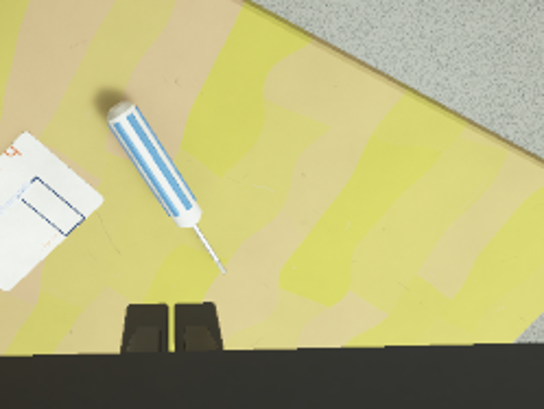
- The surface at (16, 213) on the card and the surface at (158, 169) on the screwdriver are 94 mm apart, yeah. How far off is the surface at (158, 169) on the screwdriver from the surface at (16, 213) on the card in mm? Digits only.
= 94
